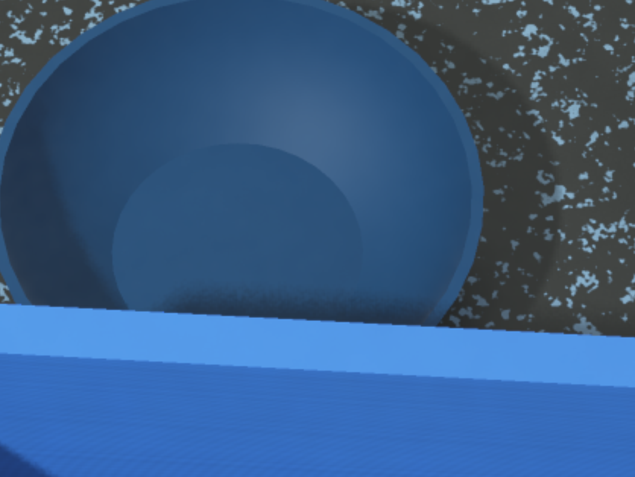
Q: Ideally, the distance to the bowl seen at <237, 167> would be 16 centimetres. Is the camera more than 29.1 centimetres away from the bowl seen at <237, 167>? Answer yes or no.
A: Yes.
